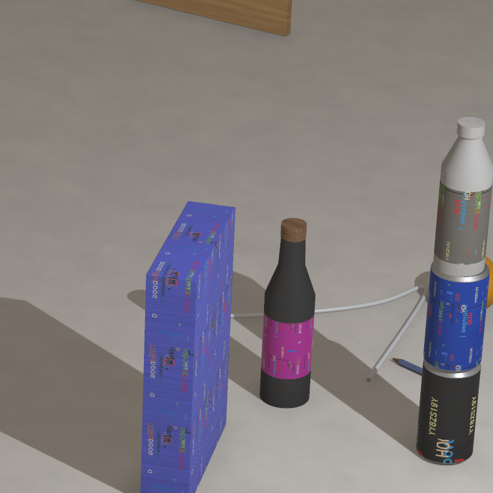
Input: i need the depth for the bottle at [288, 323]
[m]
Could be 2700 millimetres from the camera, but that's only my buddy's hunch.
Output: 2.89m
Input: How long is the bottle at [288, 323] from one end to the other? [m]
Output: 0.24m
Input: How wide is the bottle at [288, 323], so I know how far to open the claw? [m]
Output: 0.06m
